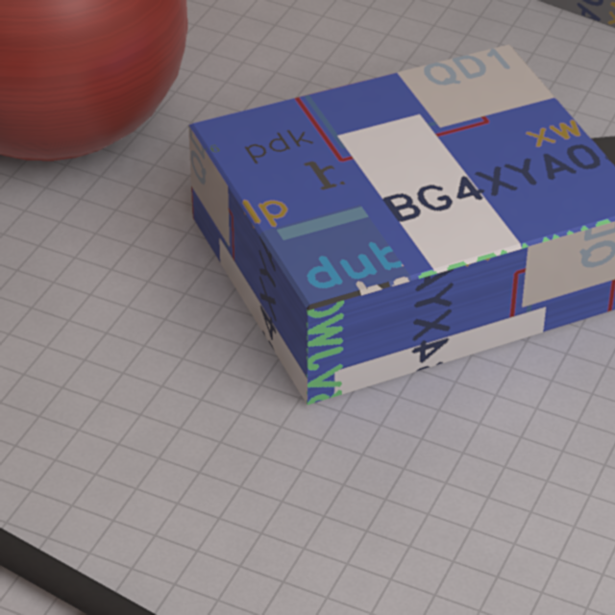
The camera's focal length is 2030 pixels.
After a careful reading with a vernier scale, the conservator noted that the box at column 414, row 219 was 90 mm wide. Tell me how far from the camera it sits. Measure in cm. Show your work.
Actual size ≈ 9.0 cm (your figure)
Opposite edges: (226, 271), (603, 154)
Size in pixels = √((603 − 226)² + (271 − 154)²) = 395 px
Depth = focal length × actual size ÷ size in pixels = 2030 × 9.0 ÷ 395 = 46.3 cm
